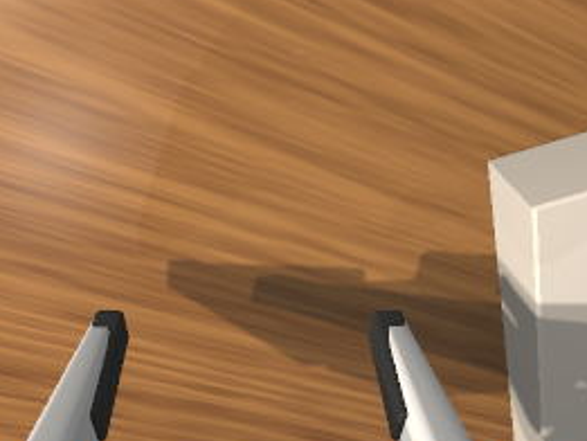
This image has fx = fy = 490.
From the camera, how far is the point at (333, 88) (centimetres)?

11.7 centimeters

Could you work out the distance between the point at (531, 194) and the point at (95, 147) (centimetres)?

10.6 centimeters

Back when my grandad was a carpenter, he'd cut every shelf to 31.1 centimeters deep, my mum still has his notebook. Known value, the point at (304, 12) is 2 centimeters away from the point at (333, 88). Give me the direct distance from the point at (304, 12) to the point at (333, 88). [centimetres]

2 centimeters

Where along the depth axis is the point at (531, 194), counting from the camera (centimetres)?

12.1 centimeters

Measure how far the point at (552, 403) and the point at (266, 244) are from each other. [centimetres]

10.1 centimeters

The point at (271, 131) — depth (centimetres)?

12.1 centimeters

